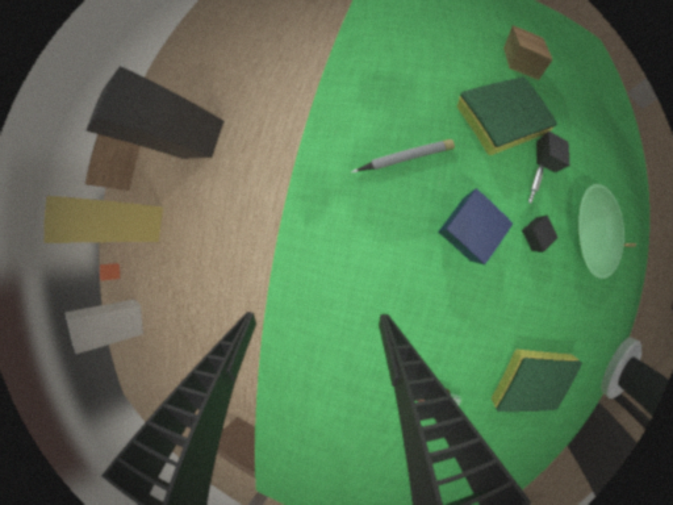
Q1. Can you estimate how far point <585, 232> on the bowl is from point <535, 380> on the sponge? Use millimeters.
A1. 157 mm

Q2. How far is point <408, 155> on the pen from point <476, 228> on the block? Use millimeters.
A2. 85 mm

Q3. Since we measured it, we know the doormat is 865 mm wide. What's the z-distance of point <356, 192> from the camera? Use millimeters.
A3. 195 mm

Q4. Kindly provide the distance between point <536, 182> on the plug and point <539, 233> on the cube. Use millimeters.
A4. 52 mm

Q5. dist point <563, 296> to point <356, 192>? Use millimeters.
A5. 239 mm

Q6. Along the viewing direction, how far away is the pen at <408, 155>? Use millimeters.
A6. 172 mm

